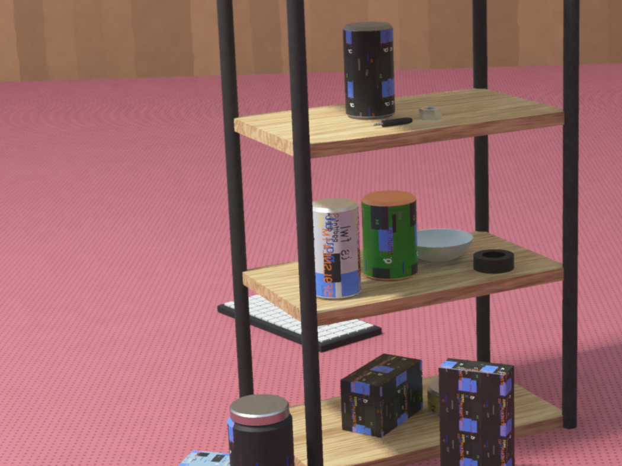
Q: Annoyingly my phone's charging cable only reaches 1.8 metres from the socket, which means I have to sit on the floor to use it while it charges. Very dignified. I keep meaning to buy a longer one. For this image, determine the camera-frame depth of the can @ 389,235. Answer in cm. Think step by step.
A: Actual size ~ 7.2 cm
Opposite edges: (362, 236), (416, 235)
Size in the image = sqrt((416 - 362)**2 + (236 - 235)**2) = 54 px
Focal length ~ 1460 px
Depth = focal length * actual size / size in the image = 1460 * 7.2 / 54 = 194.7 cm
